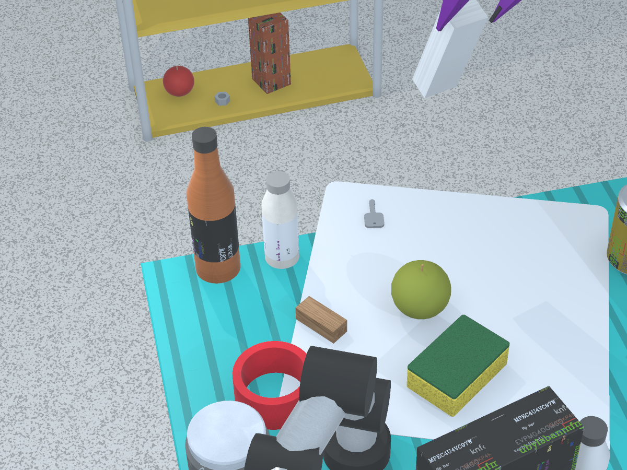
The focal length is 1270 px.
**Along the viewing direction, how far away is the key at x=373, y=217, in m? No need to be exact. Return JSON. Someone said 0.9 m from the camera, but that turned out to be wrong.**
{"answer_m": 1.8}

